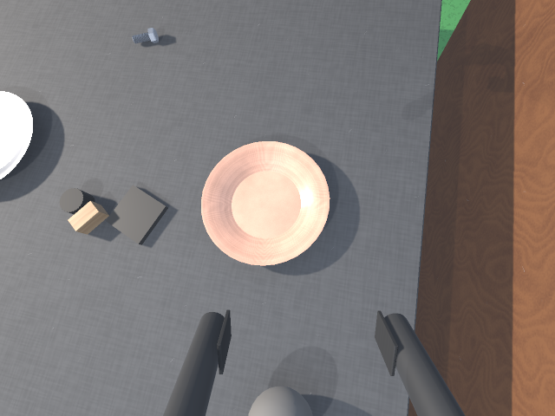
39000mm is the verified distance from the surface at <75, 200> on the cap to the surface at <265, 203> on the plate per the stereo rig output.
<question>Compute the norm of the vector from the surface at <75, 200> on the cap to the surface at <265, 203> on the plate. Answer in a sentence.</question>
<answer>39000mm can't be right. It looks like about 253mm.</answer>
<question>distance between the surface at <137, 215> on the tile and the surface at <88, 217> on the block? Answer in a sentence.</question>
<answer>I get 60mm.</answer>
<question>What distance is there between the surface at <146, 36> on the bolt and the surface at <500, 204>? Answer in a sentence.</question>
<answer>It's about 611mm.</answer>
